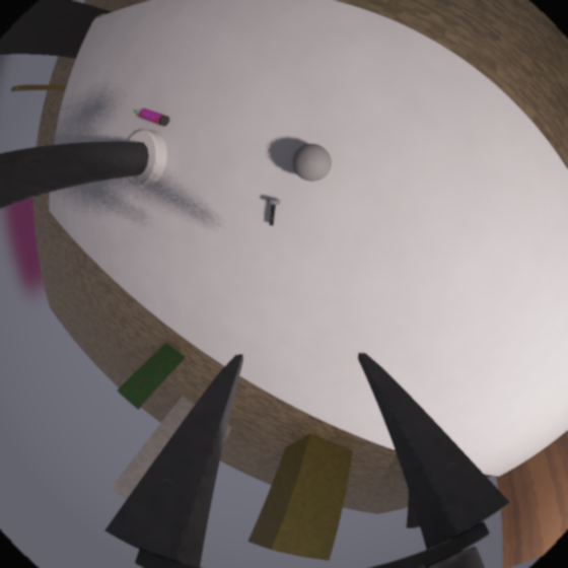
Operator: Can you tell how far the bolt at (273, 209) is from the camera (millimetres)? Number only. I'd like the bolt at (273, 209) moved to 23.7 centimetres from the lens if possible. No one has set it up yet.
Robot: 253
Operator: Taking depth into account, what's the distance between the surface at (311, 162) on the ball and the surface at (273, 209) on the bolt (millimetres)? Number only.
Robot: 76
